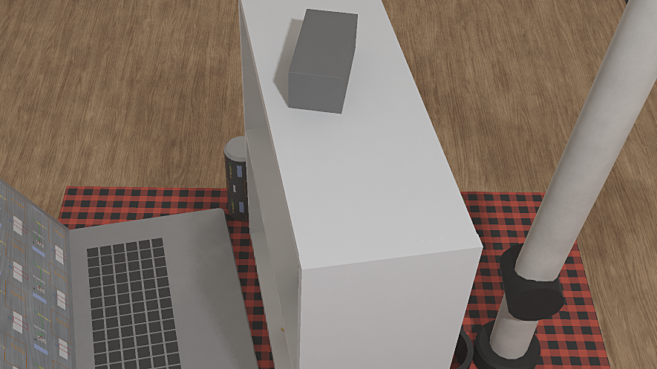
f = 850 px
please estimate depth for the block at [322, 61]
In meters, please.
around 0.805 m
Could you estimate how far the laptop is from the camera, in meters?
around 1.176 m
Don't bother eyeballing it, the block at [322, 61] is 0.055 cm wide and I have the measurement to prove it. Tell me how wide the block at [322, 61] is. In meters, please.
That 0.055 cm doesn't fit this picture. I'd estimate 0.055 m.
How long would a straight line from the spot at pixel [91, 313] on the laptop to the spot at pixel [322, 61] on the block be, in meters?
around 0.546 m
